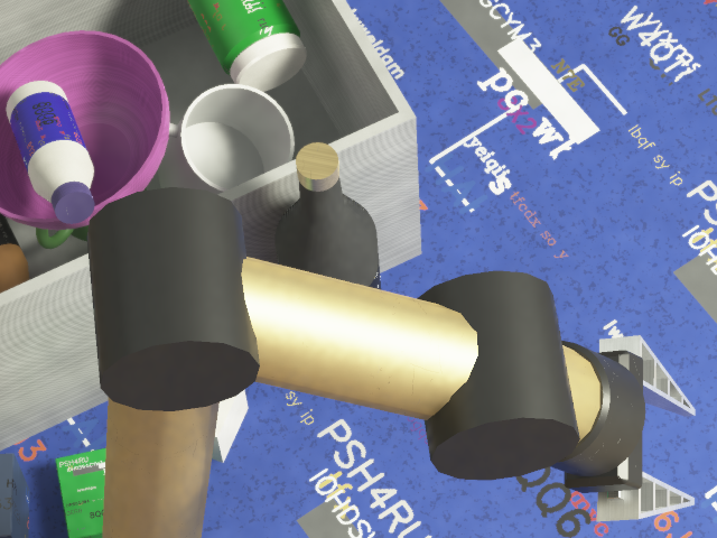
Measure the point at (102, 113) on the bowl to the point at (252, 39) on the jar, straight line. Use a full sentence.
A straight line from the point at (102, 113) on the bowl to the point at (252, 39) on the jar would be 0.4 feet long.

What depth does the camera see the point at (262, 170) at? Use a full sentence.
The distance from the camera to the point at (262, 170) is 6.6 feet.

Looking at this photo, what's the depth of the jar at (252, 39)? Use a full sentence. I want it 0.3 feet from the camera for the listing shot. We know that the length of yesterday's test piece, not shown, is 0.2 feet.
Measured from the camera, the jar at (252, 39) is 6.3 feet away.

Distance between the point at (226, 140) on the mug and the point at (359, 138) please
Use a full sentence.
The 3D distance between the point at (226, 140) on the mug and the point at (359, 138) comes to 0.7 feet.

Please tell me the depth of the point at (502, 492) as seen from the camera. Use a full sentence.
The z-distance from the camera to the point at (502, 492) is 6.3 feet.

